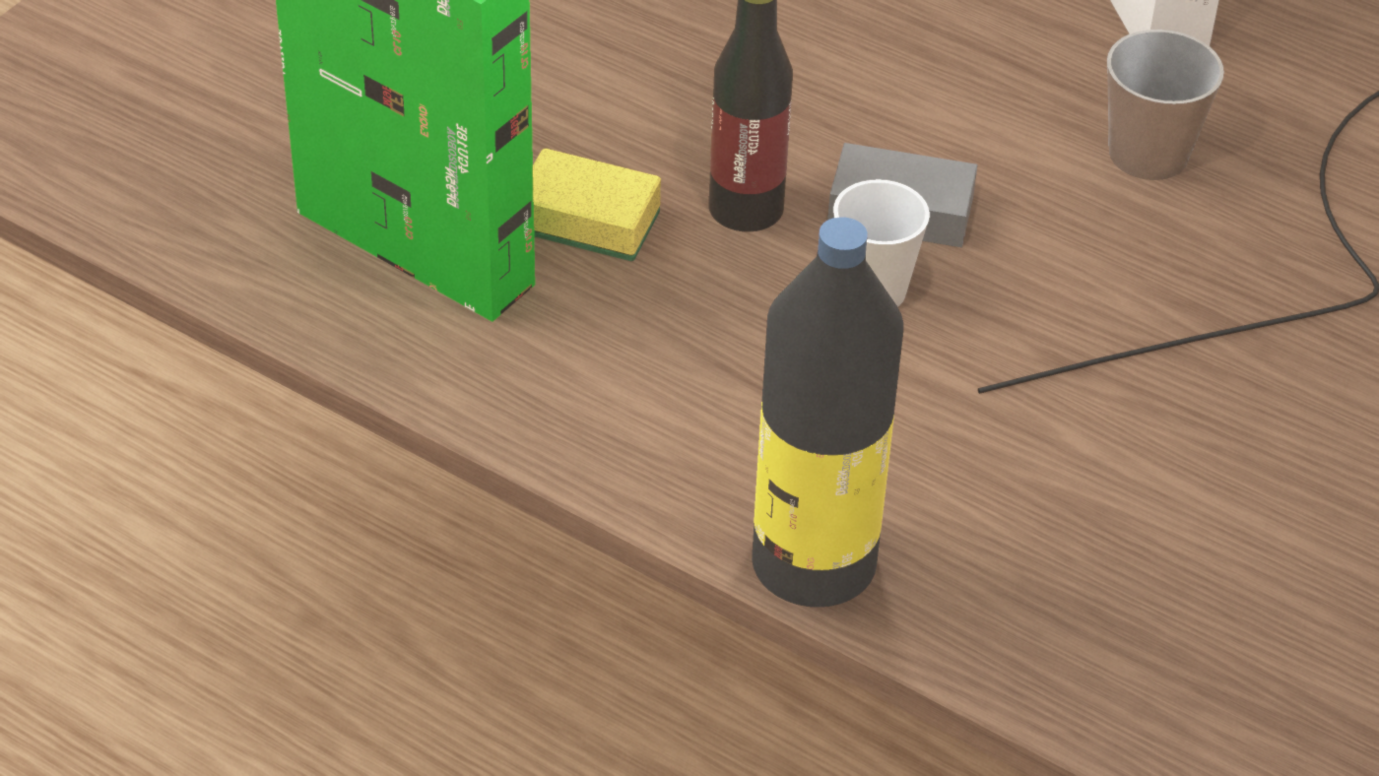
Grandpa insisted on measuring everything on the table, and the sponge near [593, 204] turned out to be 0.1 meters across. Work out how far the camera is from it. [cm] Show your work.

Physical size ~ 10.0 cm (from the question)
Endpoints: (533, 191), (654, 221)
Size in the image = sqrt((654 - 533)**2 + (221 - 191)**2) = 125 px
Focal length ~ 2770 px
Depth = focal length * physical size / size in the image = 2770 * 10.0 / 125 = 221.6 cm
